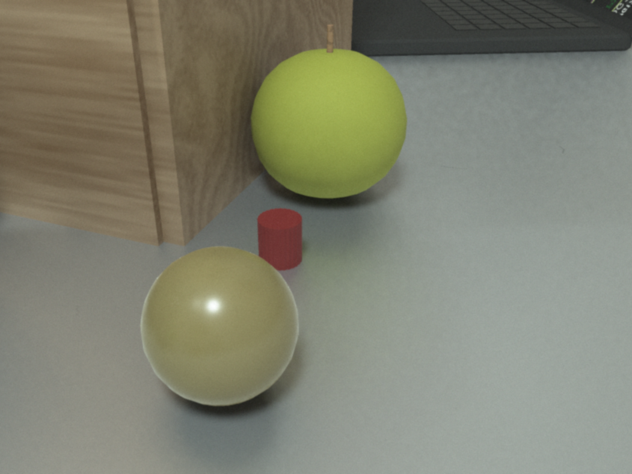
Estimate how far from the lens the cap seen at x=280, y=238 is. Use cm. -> approx. 21 cm
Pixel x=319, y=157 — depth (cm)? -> approx. 23 cm
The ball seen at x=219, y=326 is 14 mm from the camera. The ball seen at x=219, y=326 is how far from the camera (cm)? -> I think there's been a mix-up: it looks like 14 cm, not 14 mm.
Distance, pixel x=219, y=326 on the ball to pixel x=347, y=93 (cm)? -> approx. 12 cm
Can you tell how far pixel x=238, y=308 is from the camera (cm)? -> approx. 14 cm
